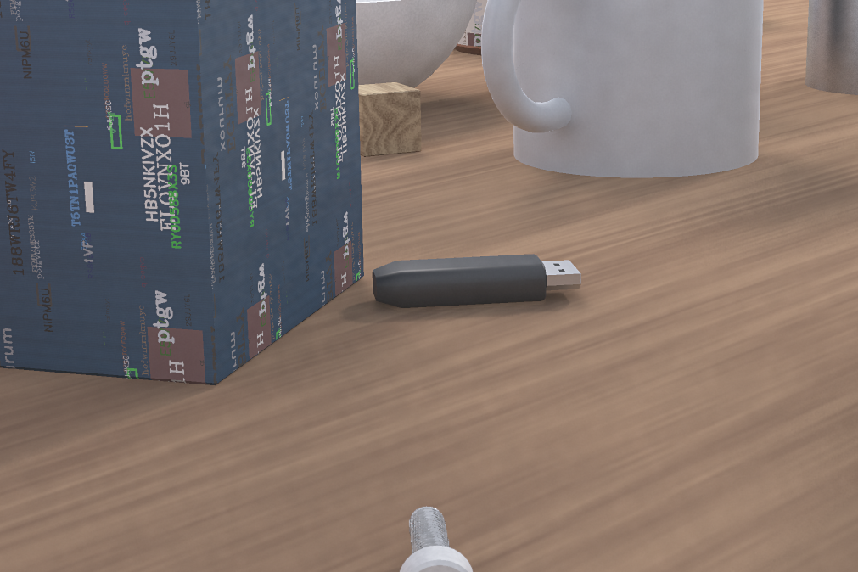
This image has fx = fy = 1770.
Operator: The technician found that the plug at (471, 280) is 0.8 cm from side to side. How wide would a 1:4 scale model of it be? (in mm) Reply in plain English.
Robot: That would be 2 mm.
